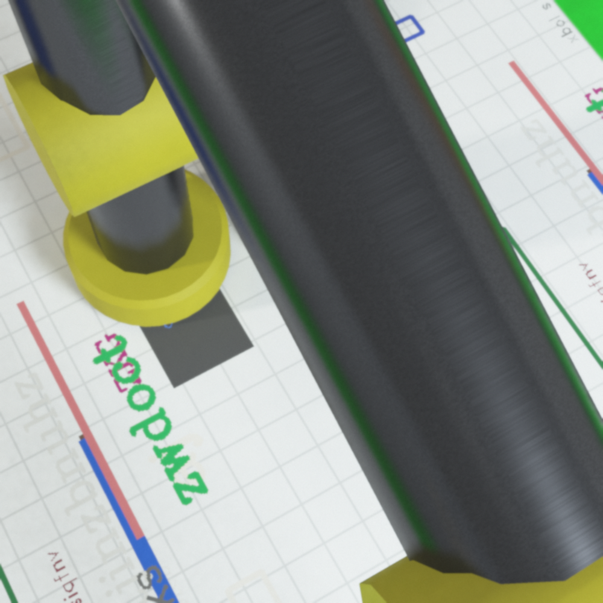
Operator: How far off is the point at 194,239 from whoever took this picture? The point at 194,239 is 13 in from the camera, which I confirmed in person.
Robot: Depth: 13 in.
